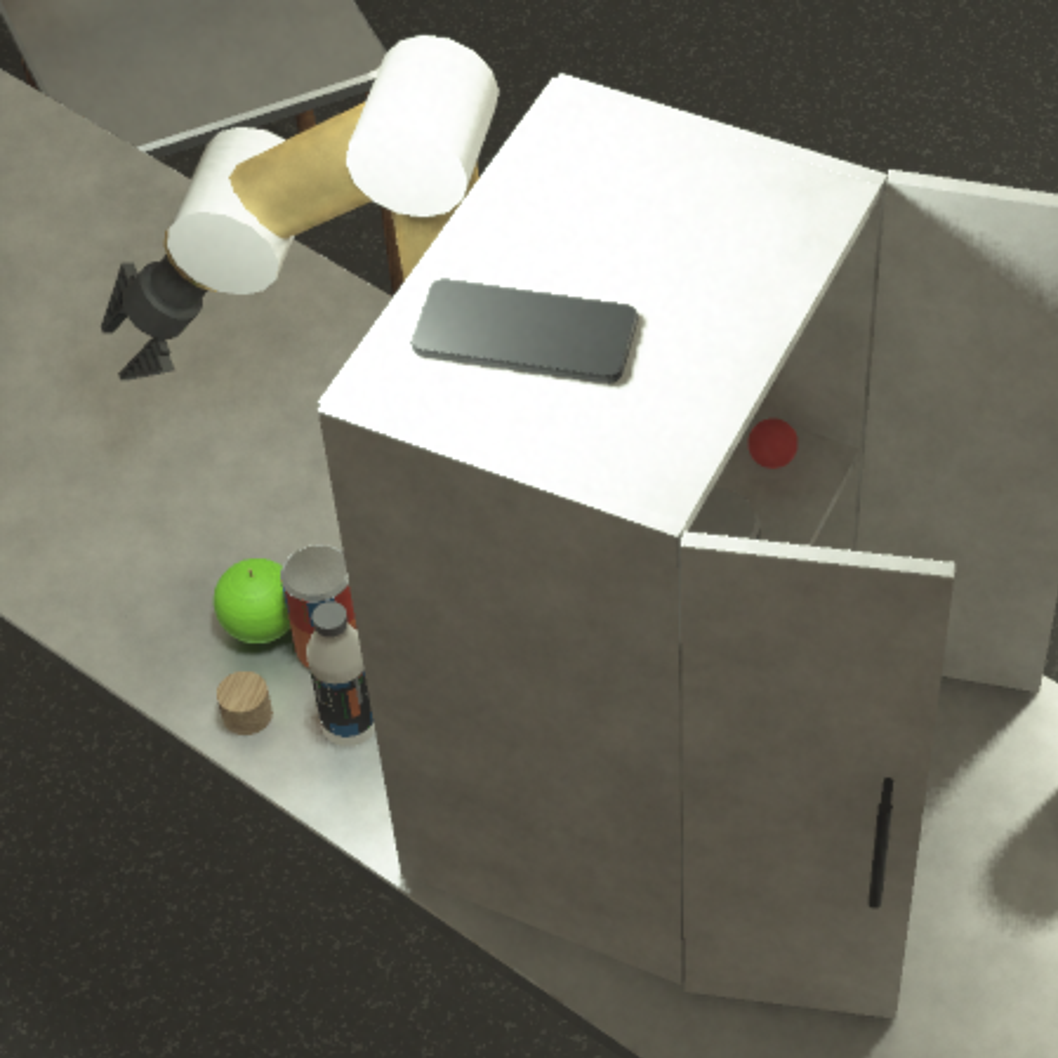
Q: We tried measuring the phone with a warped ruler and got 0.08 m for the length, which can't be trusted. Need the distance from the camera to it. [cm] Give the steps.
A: Actual span: about 15.4 cm
Opposite edges: (419, 315), (629, 345)
Span in pixels = sqrt((629 - 419)^2 + (345 - 315)^2) = 212 px
Focal length: about 2530 px
Distance from the camera = focal length * actual span / span in pixels = 2530 * 15.4 / 212 = 183.8 cm
